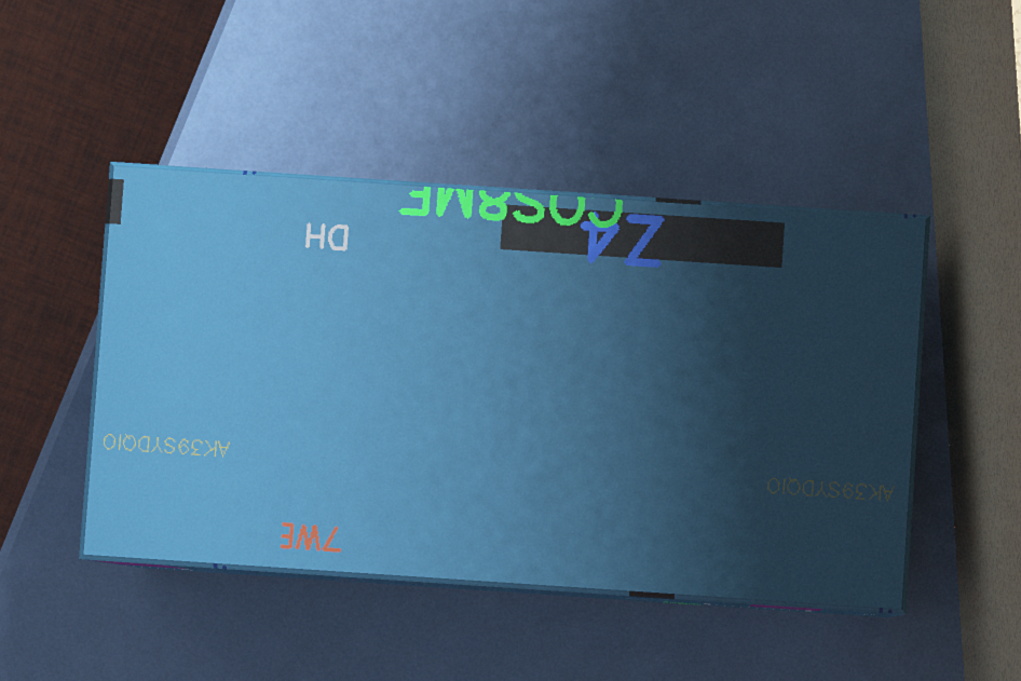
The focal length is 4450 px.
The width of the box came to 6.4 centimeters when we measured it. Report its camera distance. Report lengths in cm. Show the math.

Real span ≈ 6.4 cm (as stated)
Edges: (492, 591), (518, 189)
Apparent span = √((518 - 492)² + (591 - 189)²) = 403 px
Distance from the camera = focal length · real span / apparent span = 4450 · 6.4 / 403 = 70.7 cm
